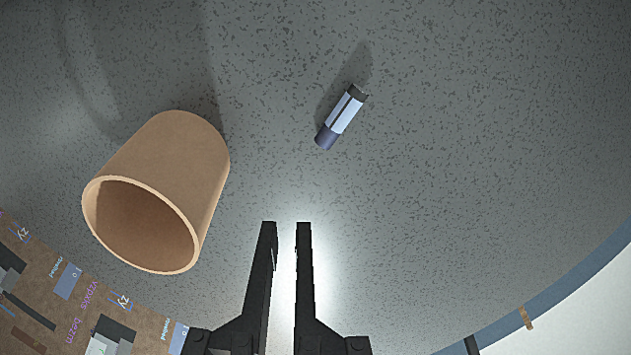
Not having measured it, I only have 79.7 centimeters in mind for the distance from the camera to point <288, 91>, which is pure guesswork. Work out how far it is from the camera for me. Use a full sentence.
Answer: Measured from the camera, point <288, 91> is 19.4 centimeters away.
